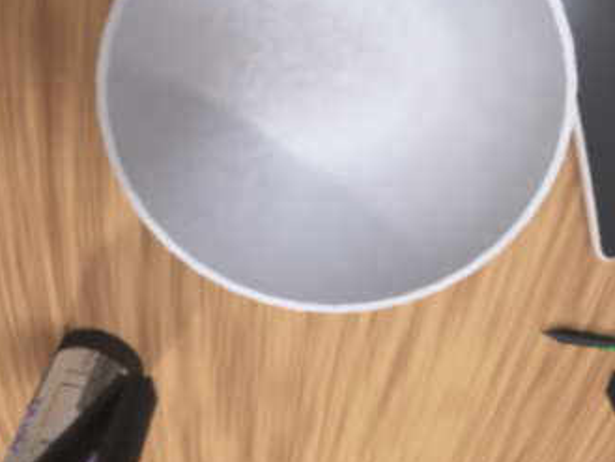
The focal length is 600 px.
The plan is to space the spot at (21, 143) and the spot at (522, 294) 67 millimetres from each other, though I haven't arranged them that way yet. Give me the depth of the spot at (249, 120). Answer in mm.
Approximately 213 millimetres.

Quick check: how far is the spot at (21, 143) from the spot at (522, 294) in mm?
They're about 226 millimetres apart.

